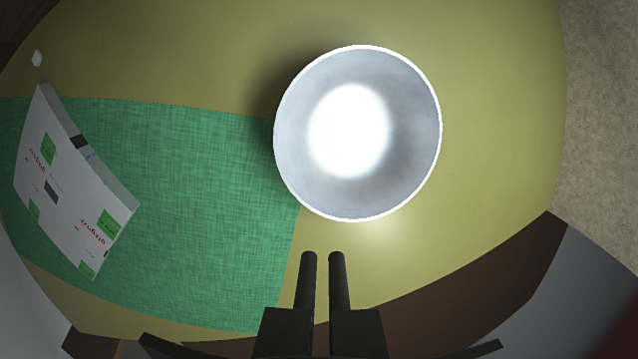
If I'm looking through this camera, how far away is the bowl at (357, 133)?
23.6 centimeters
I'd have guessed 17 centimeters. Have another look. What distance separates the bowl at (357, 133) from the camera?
23.6 centimeters
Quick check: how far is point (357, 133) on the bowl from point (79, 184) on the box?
33.8 centimeters
